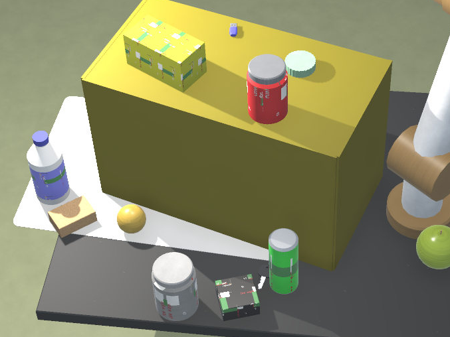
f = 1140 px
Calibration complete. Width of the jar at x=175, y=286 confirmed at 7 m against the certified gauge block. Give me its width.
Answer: About 7 centimeters, going by the photo. Is 7 m a typo?
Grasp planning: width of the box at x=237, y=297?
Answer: 7 centimeters
